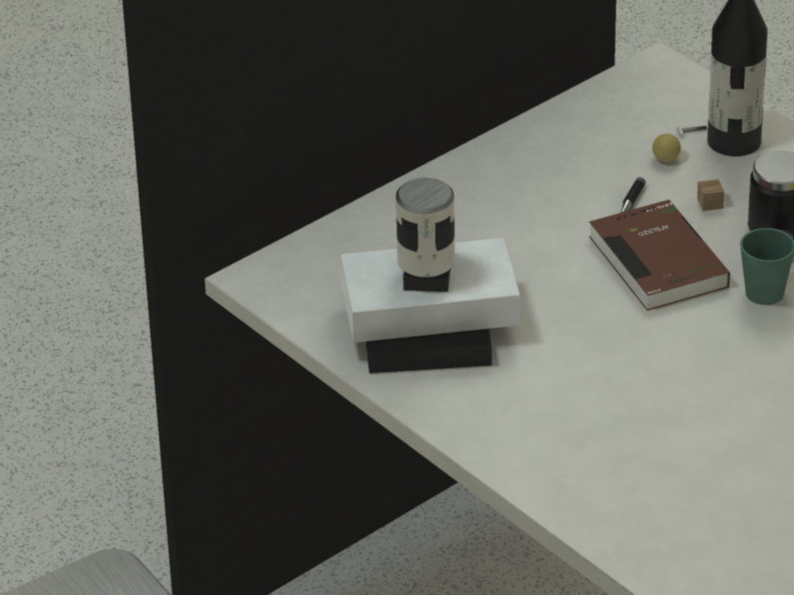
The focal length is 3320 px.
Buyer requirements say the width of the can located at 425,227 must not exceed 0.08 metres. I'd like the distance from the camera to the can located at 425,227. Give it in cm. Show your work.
Real size ~ 7.3 cm
Edge pixels: (397, 227), (454, 227)
Size in the image = 454 - 397 = 57 px
Distance = focal length * real size / size in the image = 3320 * 7.3 / 57 = 425.2 cm
